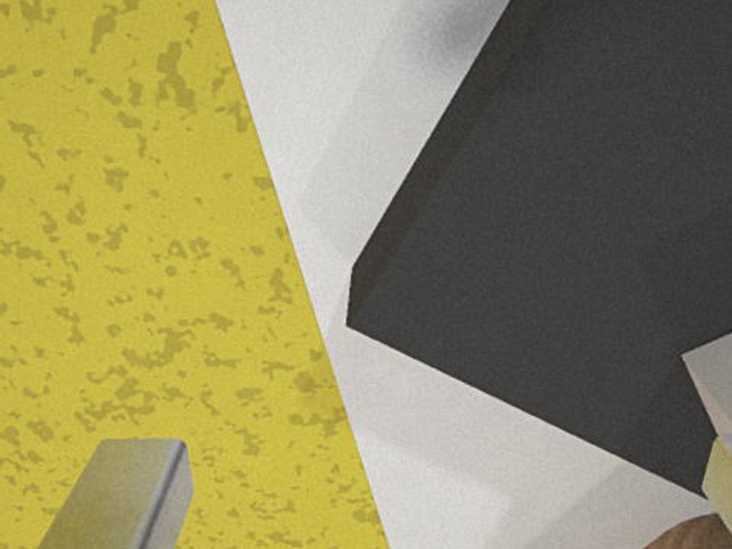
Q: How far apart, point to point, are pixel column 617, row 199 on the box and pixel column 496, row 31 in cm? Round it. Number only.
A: 5
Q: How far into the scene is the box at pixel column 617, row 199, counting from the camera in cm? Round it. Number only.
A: 14
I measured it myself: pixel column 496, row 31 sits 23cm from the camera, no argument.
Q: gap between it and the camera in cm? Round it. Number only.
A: 23
